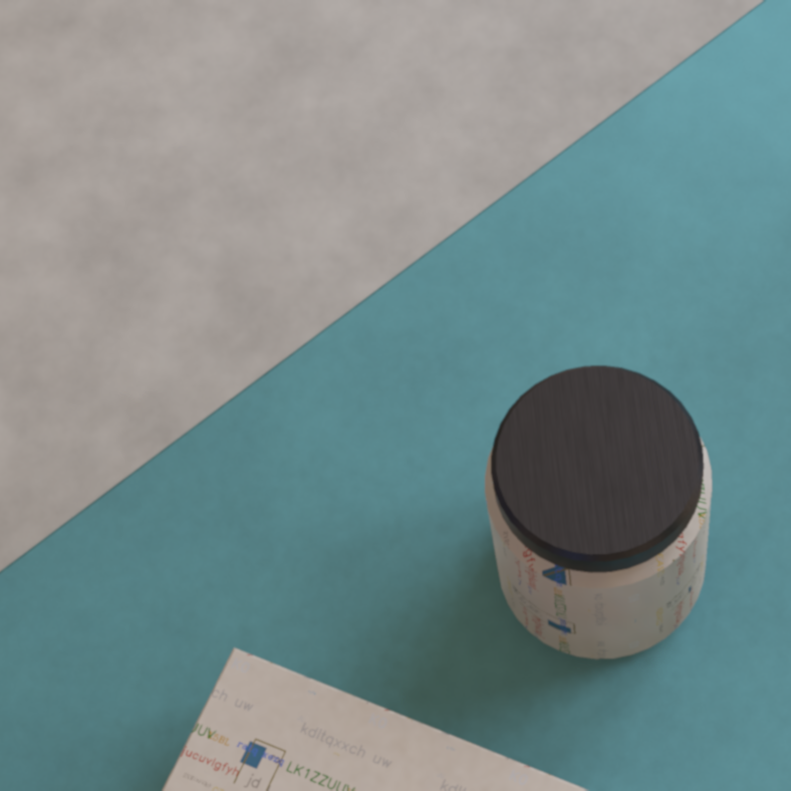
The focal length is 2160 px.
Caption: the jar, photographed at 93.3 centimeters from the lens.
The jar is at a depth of 93.3 centimeters.
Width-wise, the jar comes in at 9.8 centimeters.
